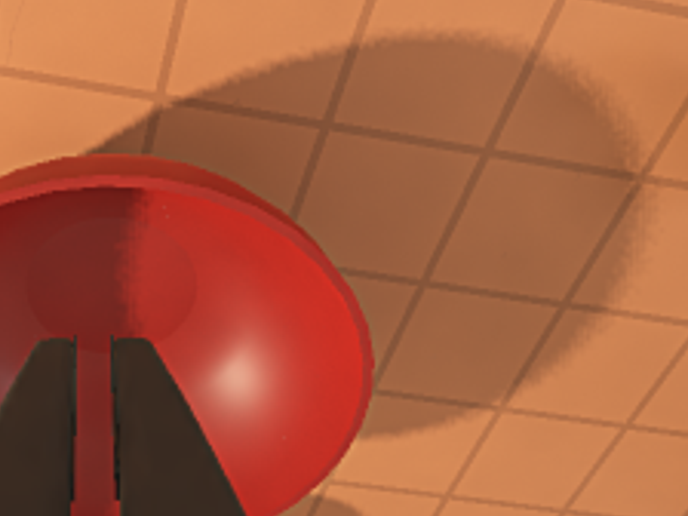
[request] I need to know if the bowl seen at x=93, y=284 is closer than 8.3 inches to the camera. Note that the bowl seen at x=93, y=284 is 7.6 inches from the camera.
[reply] yep
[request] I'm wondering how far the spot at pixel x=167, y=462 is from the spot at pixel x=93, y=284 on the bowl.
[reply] 4.5 inches
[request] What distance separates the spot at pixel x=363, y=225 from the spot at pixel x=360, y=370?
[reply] 1.7 inches
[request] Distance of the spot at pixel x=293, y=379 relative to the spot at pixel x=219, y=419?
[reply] 1 inch
